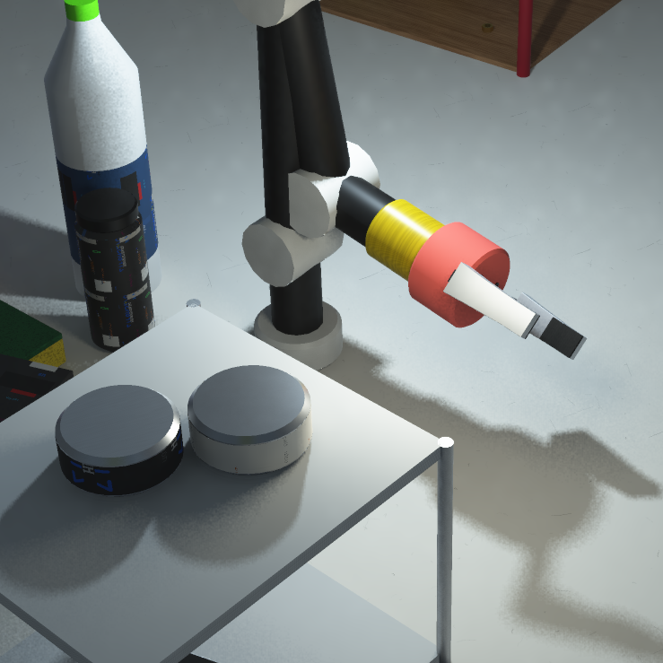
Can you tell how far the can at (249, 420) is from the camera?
About 1149 millimetres

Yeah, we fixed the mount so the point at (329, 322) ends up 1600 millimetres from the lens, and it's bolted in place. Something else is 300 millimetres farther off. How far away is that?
1900 millimetres

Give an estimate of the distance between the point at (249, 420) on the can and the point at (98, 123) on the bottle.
About 521 millimetres

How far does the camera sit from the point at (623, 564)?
About 1381 millimetres

